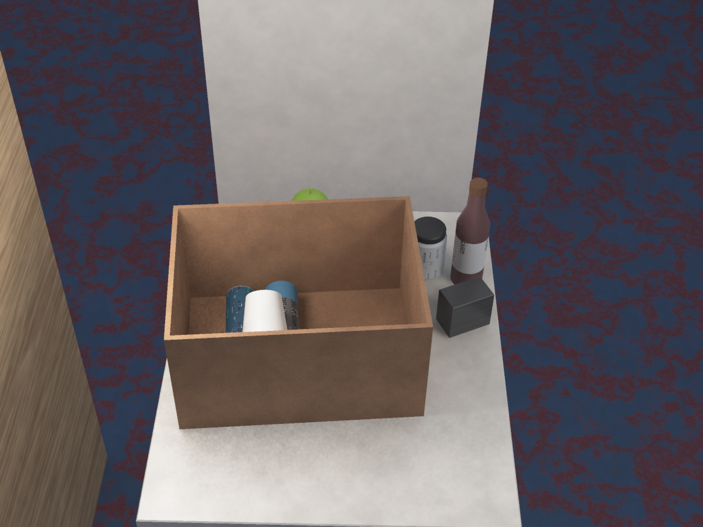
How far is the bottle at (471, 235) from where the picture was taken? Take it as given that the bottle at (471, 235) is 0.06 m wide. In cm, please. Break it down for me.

True size ≈ 6.0 cm (your figure)
Edges: (456, 229), (488, 233)
Size in pixels = √((488 - 456)² + (233 - 229)²) = 32 px
Focal length ≈ 1030 px
Depth = focal length × true size / size in pixels = 1030 × 6.0 / 32 = 193.1 cm
